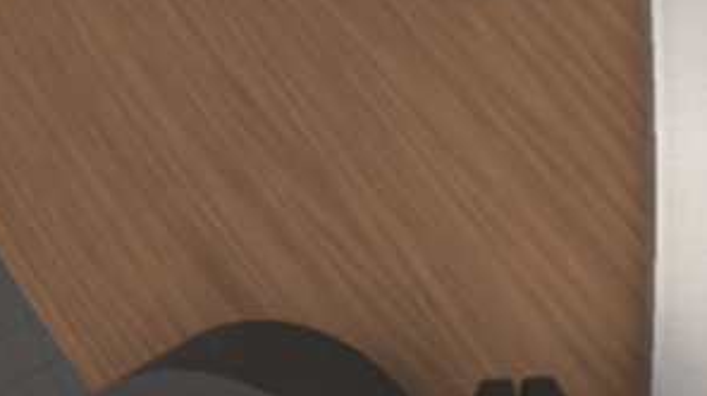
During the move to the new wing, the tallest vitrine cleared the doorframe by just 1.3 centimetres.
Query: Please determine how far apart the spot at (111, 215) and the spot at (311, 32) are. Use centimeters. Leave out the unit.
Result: 8.1
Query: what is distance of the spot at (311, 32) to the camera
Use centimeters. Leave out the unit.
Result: 18.4
